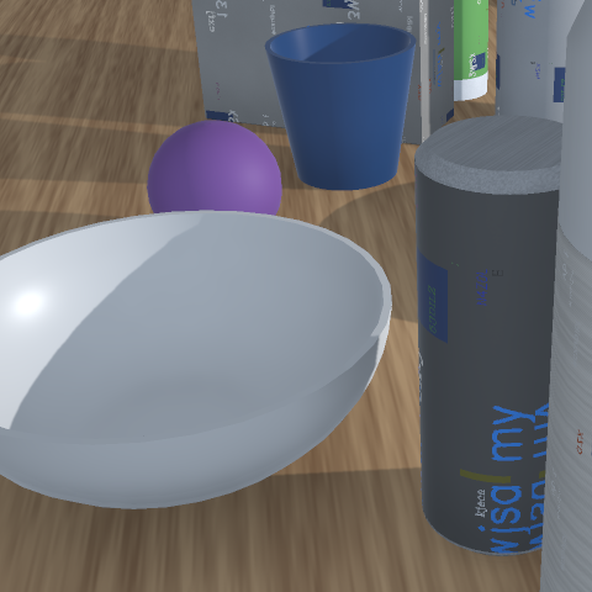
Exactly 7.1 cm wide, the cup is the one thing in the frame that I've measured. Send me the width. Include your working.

Actual span = 7.1 cm (as stated)
So the width is 7.1 cm.
